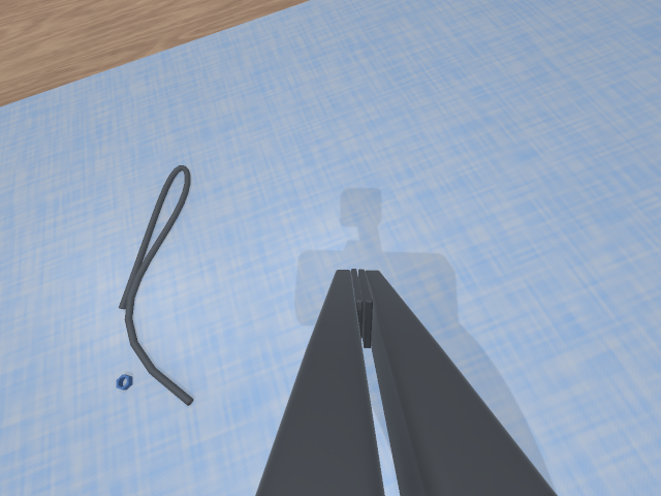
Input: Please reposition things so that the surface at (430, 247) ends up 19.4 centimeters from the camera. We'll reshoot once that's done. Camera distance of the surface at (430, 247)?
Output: around 26.6 centimeters
